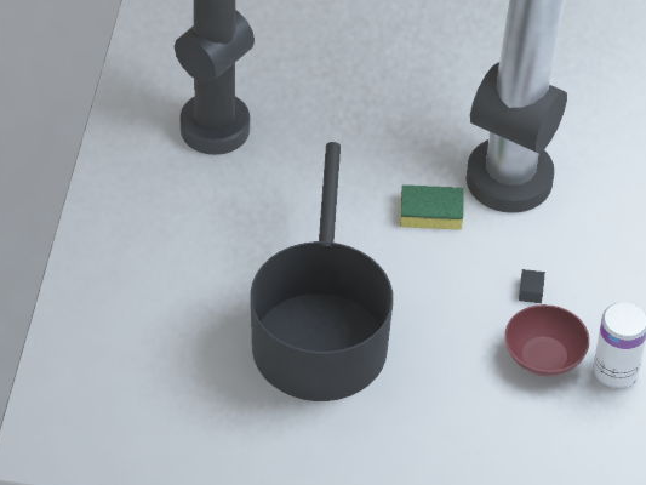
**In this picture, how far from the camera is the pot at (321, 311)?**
about 12 ft

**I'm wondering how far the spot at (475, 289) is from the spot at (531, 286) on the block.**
about 0.3 ft

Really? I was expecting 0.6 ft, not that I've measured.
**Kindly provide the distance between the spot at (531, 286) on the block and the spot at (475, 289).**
about 0.3 ft

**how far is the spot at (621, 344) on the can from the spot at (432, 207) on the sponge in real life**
about 1.3 ft

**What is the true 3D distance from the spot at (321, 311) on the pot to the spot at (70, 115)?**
about 4.9 ft

